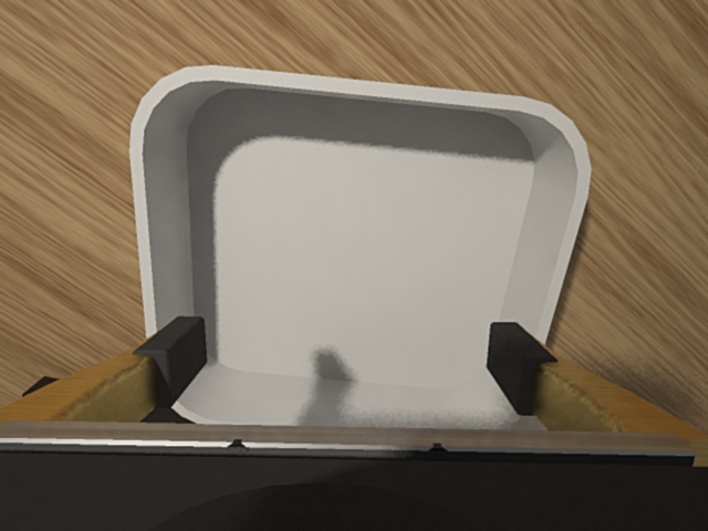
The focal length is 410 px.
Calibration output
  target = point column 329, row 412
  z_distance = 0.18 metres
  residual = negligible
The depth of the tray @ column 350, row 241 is 0.18 metres.
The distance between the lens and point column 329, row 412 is 0.18 metres.
